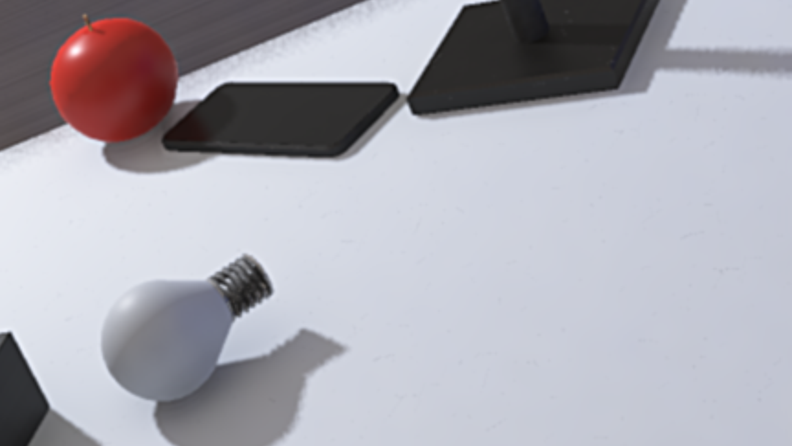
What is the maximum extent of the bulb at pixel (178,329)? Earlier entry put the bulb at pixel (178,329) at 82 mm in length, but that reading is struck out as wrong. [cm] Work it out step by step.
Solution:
Depth ≈ 90.8 cm
Opposite edges: (118, 382), (246, 254)
Size in the image = √((246 - 118)² + (382 - 254)²) = 181 px
Focal length ≈ 1880 px
True size = depth × size in the image / focal length = 90.8 × 181 / 1880 = 8.7 cm
